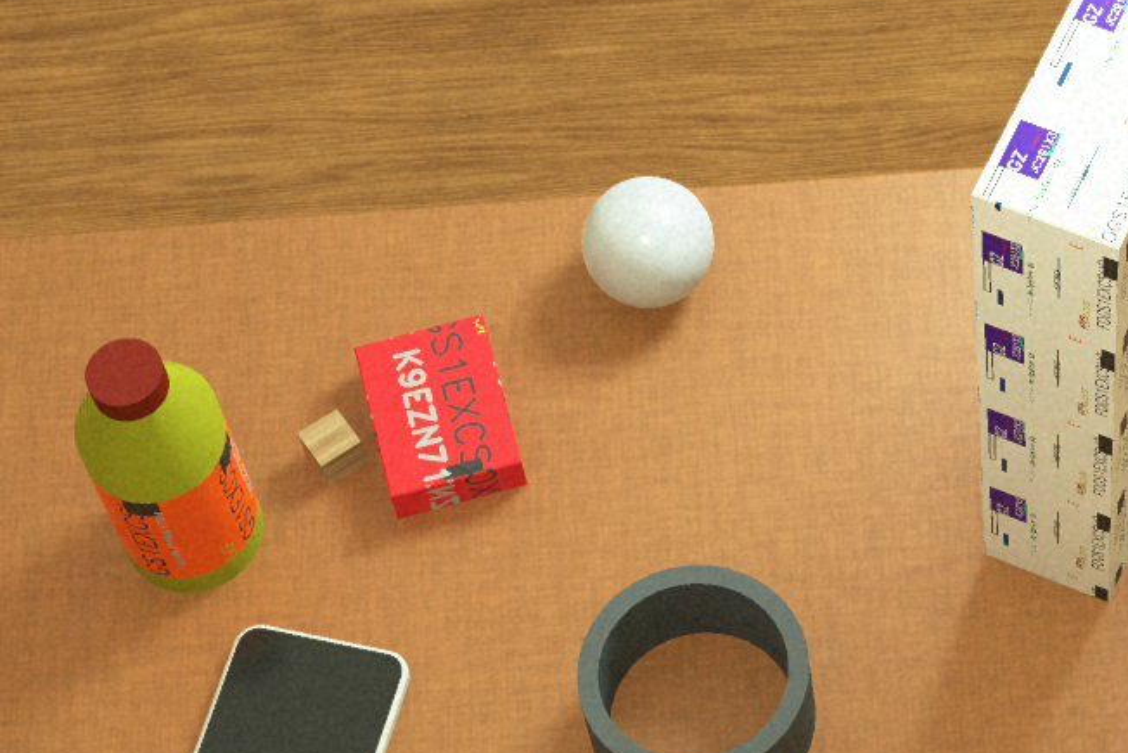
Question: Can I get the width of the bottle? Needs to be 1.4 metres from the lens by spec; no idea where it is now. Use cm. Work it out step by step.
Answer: Distance ≈ 149.5 cm
Endpoints: (99, 493), (231, 433)
Size in the image = √((231 - 99)² + (493 - 433)²) = 145 px
Focal length ≈ 3760 px
Real size = distance × size in the image / focal length = 149.5 × 145 / 3760 = 5.8 cm
